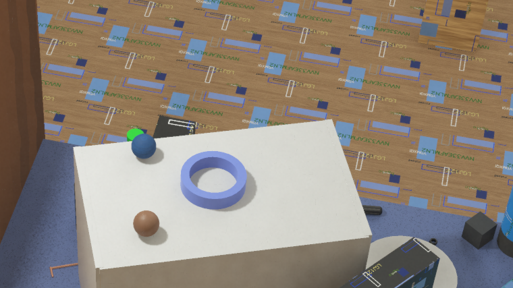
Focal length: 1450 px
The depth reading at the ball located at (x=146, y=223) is 2.17 m.
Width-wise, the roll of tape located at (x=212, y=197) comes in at 0.1 m.
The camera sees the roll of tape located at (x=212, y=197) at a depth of 2.22 m.
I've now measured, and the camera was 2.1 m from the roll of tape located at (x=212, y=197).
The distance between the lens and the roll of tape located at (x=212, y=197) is 2.1 m.
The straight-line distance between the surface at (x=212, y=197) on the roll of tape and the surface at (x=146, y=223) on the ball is 0.11 m.
